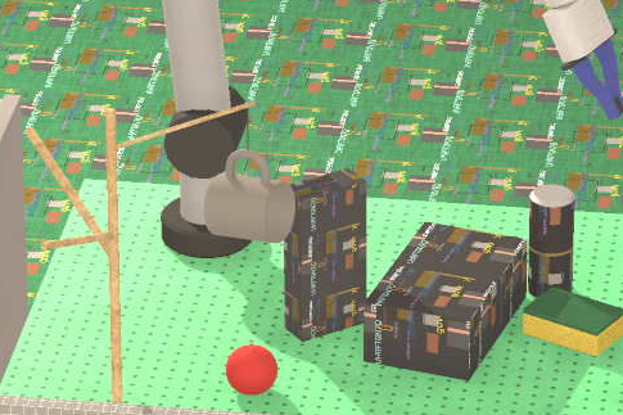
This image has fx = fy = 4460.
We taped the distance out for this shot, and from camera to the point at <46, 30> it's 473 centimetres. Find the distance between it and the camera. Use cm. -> The answer is 473 centimetres.
